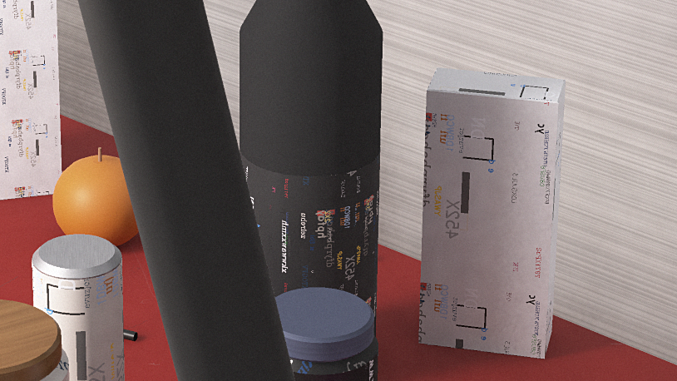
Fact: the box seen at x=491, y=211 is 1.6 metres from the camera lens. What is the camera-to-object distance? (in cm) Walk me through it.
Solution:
Depth = 160.0 cm (given)
So the depth is 160.0 cm.
